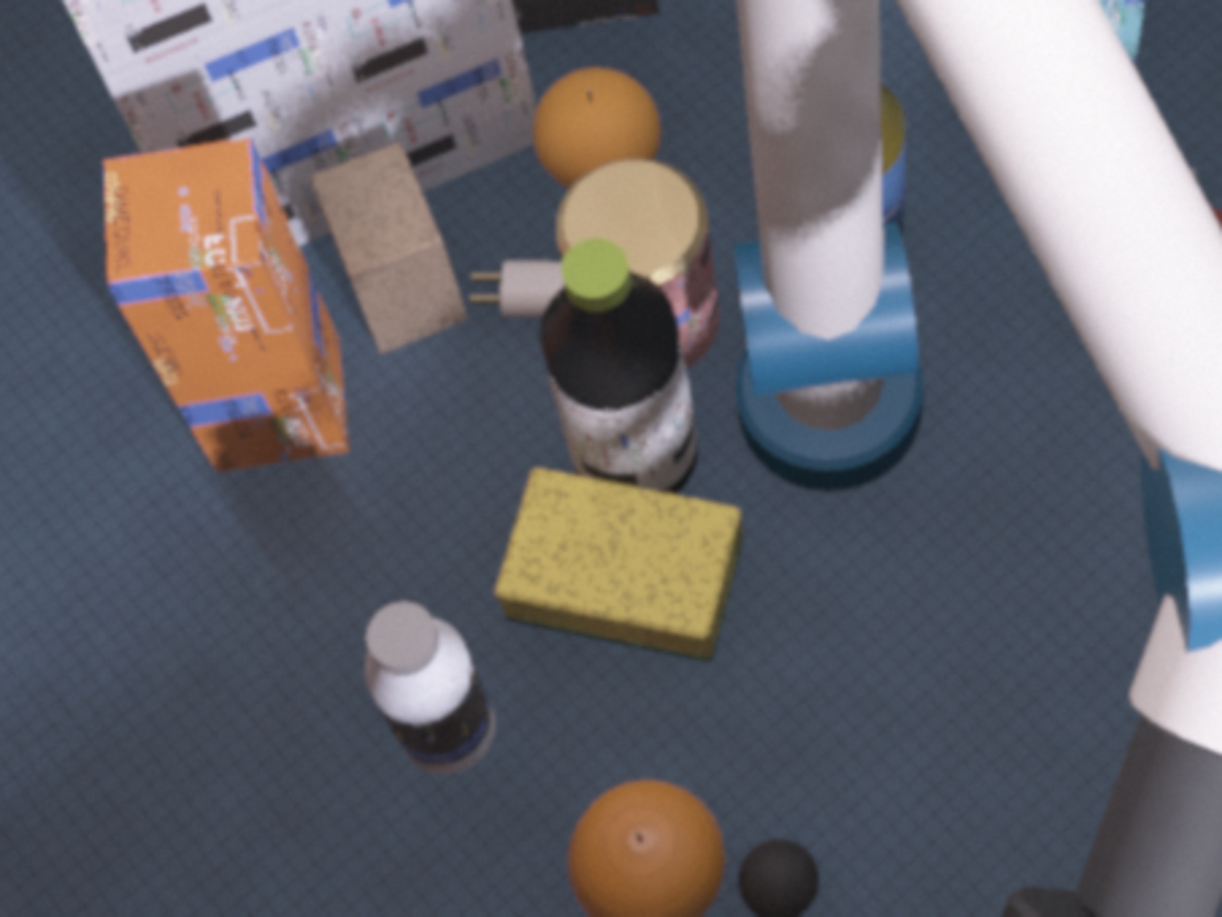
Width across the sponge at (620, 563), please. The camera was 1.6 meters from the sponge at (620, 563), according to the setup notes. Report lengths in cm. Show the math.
Depth ≈ 160.0 cm (given)
Opposite edges: (603, 640), (635, 487)
Size in pixels = √((635 - 603)² + (640 - 487)²) = 156 px
Focal length ≈ 2510 px
Actual size = depth · size in pixels / focal length = 160.0 · 156 / 2510 = 9.9 cm
